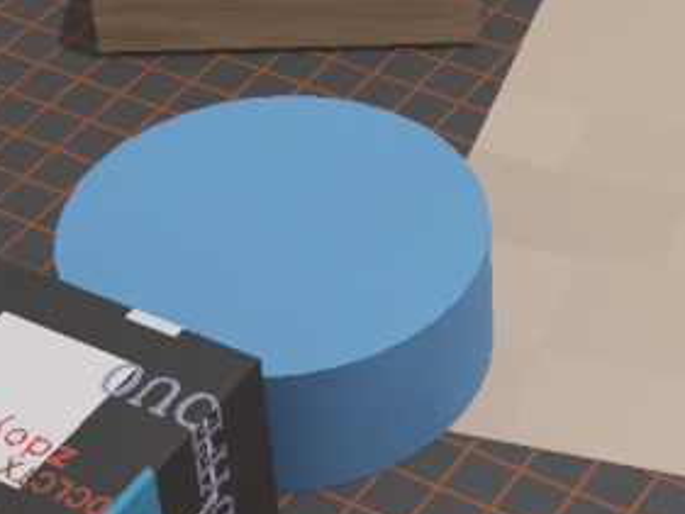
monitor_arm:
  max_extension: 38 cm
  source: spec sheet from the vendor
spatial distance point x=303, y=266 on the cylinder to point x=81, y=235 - 3 cm
